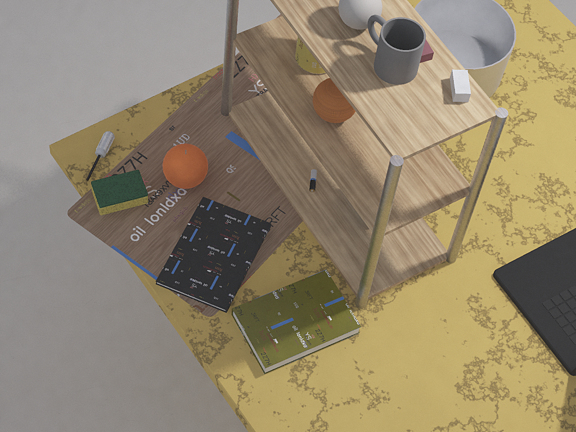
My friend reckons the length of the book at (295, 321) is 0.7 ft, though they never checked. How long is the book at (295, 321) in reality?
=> Approximately 0.6 ft.
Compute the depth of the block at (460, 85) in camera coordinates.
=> It's about 6.2 ft away.
